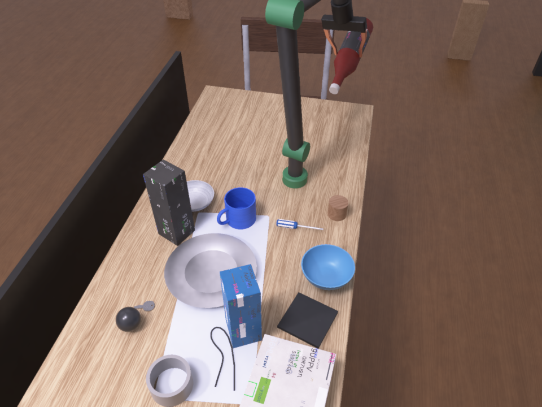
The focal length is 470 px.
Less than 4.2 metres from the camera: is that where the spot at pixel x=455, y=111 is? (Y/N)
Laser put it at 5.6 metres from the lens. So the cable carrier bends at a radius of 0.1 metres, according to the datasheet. N
